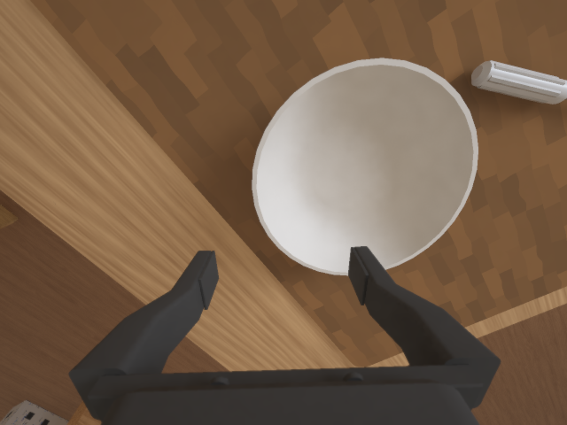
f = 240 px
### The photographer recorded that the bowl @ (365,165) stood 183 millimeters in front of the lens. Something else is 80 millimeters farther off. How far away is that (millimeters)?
263 millimeters

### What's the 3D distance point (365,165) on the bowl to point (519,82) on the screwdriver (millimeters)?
102 millimeters

